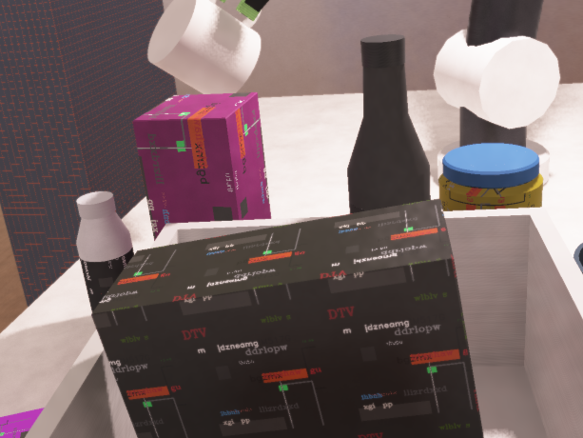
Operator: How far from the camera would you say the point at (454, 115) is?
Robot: 44.9 inches
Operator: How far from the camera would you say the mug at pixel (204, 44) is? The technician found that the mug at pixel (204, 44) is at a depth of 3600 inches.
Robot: Roughly 26.6 inches. The 3600 inches figure must have the wrong number or unit.
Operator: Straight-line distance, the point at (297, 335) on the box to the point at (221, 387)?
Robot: 1.7 inches
